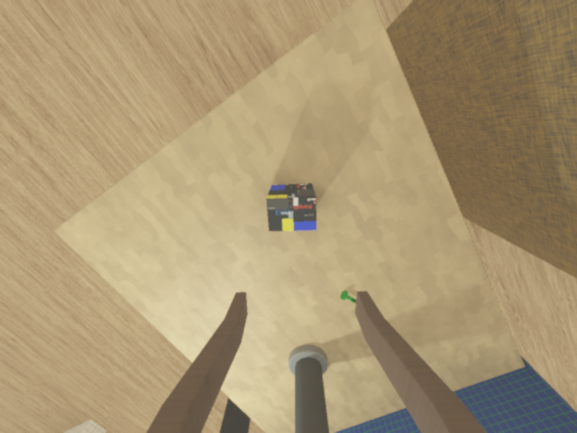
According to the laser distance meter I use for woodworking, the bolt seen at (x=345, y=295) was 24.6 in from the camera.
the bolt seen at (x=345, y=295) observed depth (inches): 24.6
